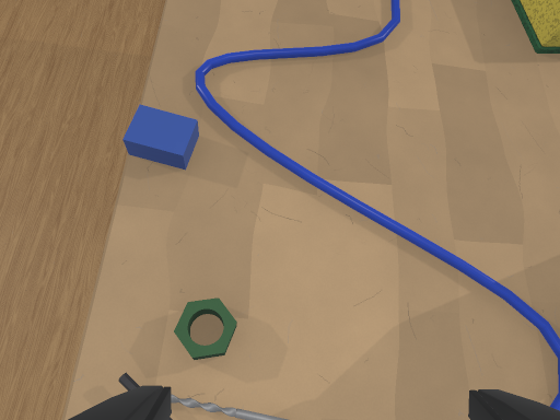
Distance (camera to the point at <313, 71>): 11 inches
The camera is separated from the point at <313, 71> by 11 inches.
